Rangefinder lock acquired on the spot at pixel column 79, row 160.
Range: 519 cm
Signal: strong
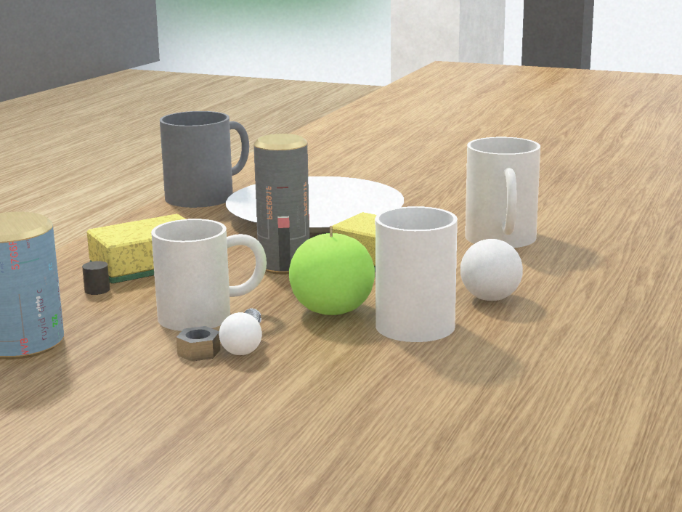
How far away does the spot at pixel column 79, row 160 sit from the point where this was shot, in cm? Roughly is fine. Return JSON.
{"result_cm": 519}
